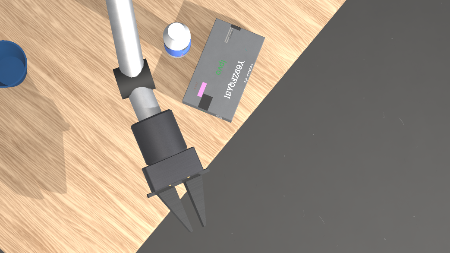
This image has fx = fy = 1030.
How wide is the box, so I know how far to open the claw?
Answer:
My estimate is 0.1 m.
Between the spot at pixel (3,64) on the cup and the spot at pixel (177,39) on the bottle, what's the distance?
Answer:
I get 0.34 m.
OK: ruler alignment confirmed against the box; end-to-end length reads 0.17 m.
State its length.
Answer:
It's 0.17 m long.
